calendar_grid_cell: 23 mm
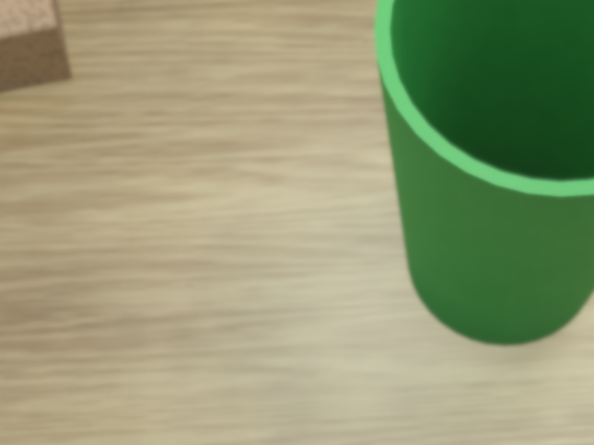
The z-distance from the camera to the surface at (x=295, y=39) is 453 mm.
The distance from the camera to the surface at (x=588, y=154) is 404 mm.
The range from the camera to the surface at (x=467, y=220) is 335 mm.
